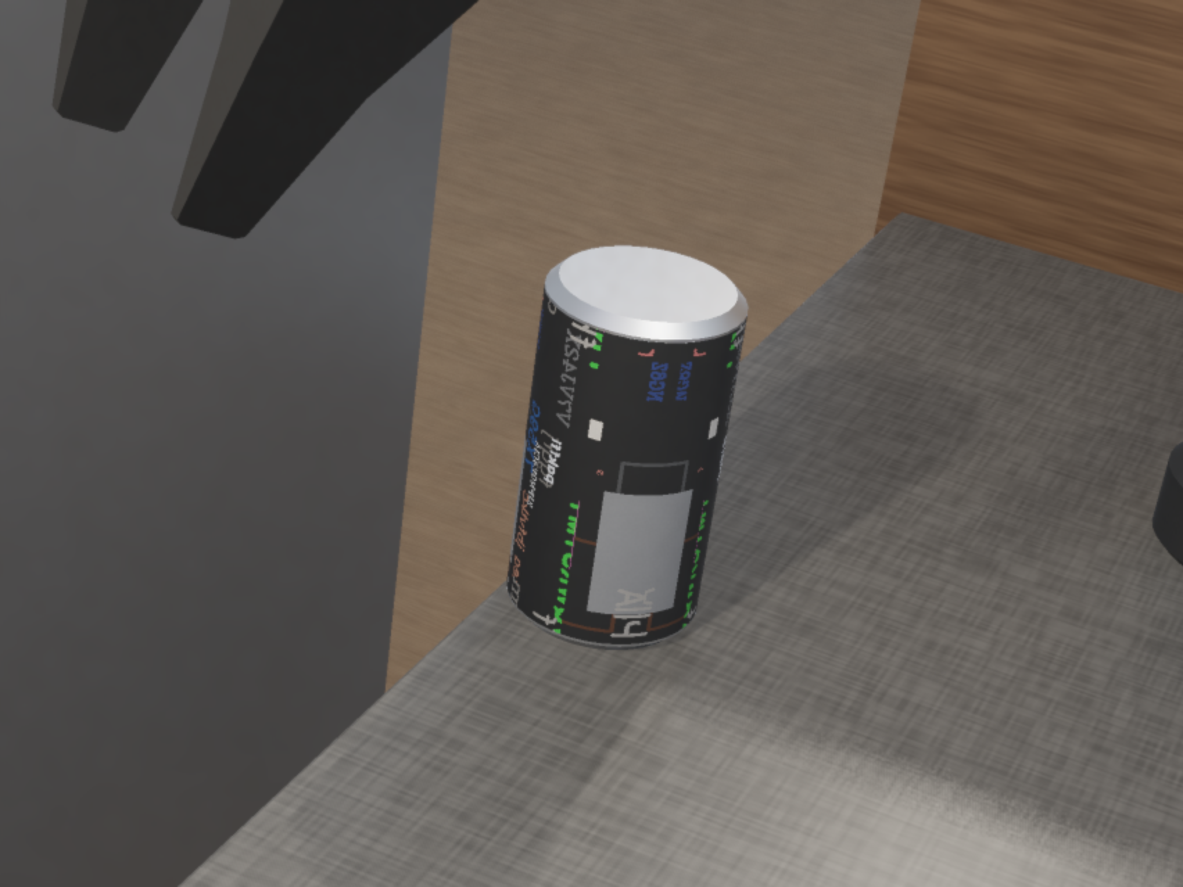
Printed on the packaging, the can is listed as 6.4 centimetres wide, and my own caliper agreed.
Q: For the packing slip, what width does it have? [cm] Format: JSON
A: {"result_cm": 6.4}
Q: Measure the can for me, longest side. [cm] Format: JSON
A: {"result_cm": 13.3}
